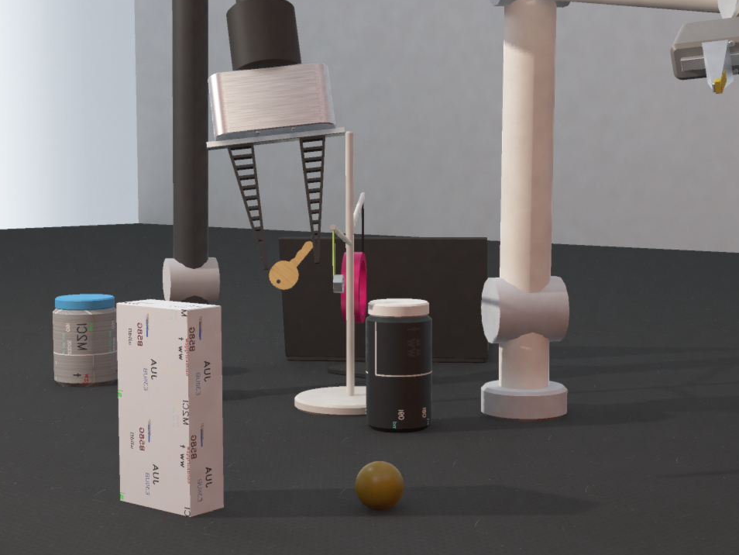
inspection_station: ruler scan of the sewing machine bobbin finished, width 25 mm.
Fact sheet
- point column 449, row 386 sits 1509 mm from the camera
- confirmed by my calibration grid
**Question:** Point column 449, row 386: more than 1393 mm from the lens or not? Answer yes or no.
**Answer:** Yes

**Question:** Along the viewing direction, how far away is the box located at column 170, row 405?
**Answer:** Roughly 958 mm

